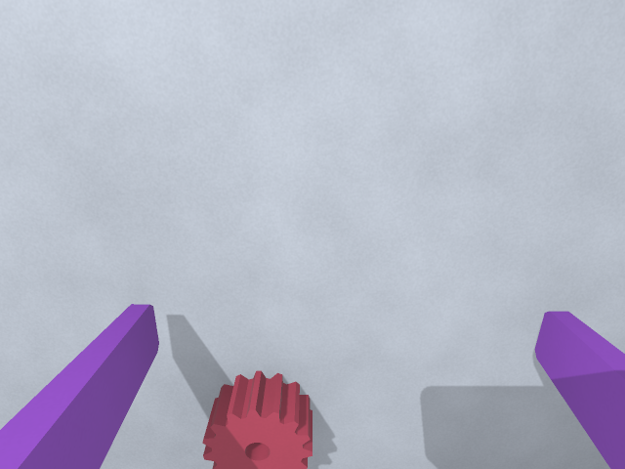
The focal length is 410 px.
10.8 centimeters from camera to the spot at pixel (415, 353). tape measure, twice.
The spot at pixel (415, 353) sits 10.8 centimeters from the camera.
